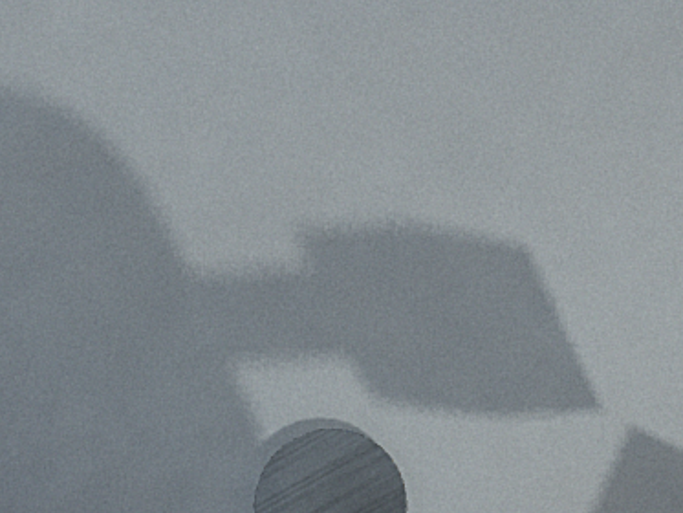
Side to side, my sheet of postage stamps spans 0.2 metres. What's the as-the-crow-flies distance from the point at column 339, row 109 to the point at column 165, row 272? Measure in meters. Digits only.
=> 0.039
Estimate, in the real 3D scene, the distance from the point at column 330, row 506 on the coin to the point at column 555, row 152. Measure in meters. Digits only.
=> 0.067
